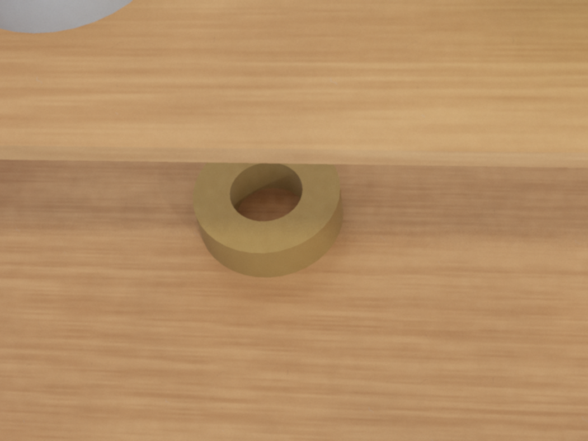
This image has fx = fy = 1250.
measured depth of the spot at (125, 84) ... 34.7 centimeters.
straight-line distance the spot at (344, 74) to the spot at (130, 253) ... 23.8 centimeters.
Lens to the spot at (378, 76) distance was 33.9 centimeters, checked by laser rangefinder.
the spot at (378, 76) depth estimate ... 33.9 centimeters.
